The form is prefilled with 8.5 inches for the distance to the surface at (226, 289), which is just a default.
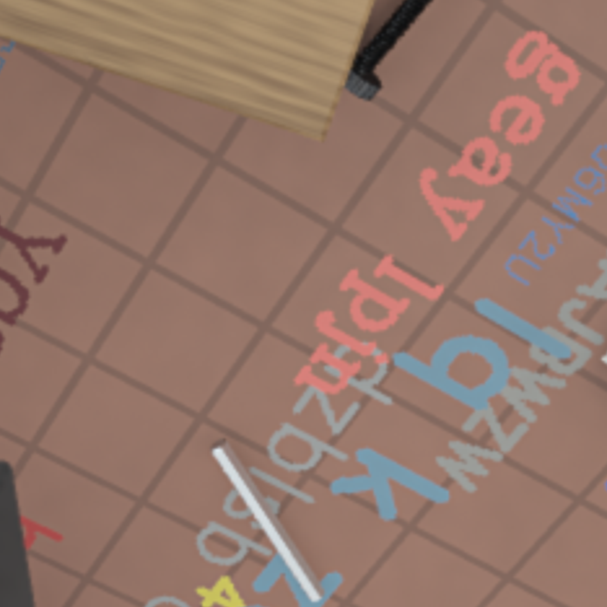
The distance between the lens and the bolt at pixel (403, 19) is 9.8 inches.
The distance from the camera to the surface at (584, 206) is 10.8 inches.
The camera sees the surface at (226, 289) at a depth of 11.5 inches.
